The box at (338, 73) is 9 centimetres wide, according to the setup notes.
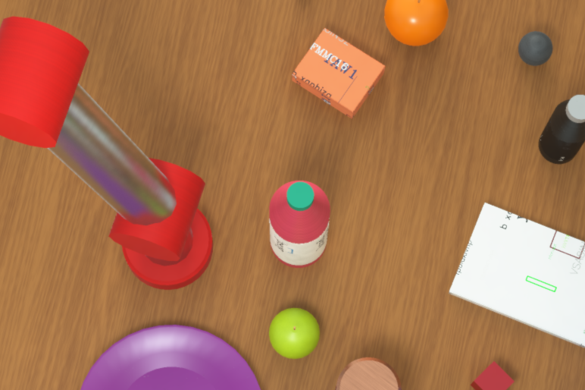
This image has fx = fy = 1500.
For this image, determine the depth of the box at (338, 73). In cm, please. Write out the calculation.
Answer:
Actual size ≈ 9.0 cm, as given
Endpoints: (307, 53), (369, 93)
Size in pixels = √((369 − 307)² + (93 − 53)²) = 74 px
Depth = focal length × actual size ÷ size in pixels = 1500 × 9.0 ÷ 74 = 182.4 cm
